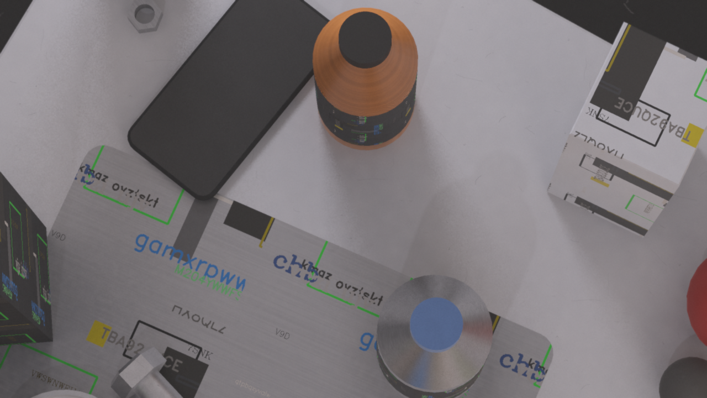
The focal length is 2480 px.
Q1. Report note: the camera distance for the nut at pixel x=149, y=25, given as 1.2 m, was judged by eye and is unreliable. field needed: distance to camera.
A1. Along the camera's viewing axis, the nut at pixel x=149, y=25 is 1.56 m out.

